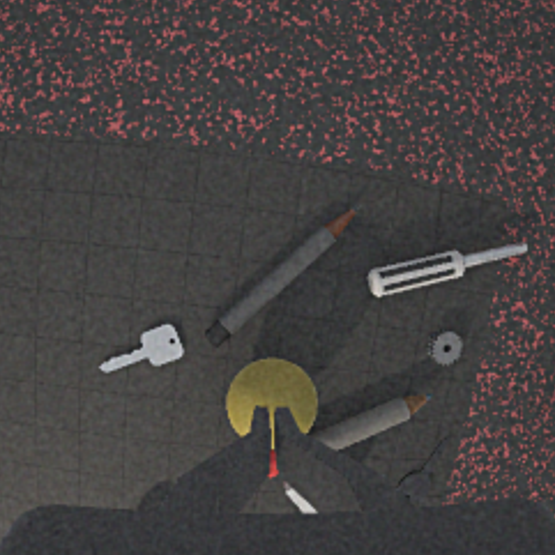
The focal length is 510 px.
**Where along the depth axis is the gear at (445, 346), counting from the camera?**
About 348 mm

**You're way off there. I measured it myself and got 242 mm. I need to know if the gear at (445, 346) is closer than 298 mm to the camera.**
Yes

